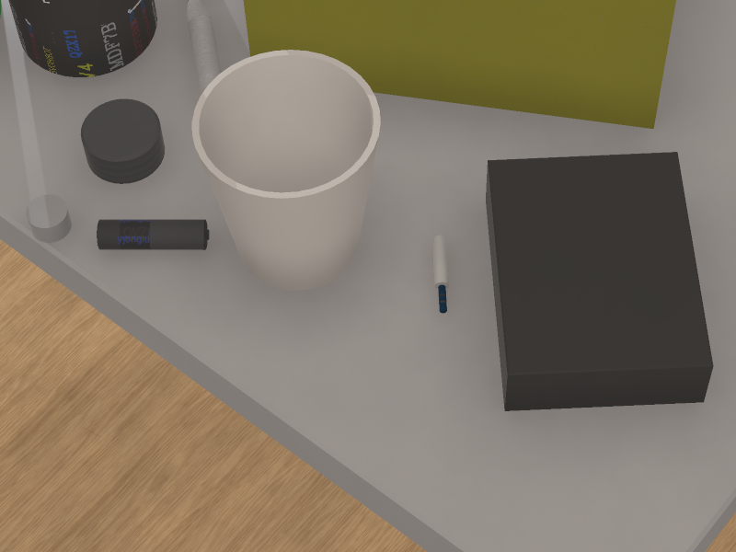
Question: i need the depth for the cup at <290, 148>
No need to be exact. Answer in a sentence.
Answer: The depth at the cup at <290, 148> is 82 cm.

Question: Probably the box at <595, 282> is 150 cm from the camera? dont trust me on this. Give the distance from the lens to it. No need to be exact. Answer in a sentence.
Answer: The depth at the box at <595, 282> is 77 cm.

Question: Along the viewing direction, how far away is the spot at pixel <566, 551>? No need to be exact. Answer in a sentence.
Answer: Measured from the camera, the spot at pixel <566, 551> is 74 cm away.

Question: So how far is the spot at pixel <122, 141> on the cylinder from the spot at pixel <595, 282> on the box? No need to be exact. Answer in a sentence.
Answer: The distance from the spot at pixel <122, 141> on the cylinder to the spot at pixel <595, 282> on the box is 24 cm.

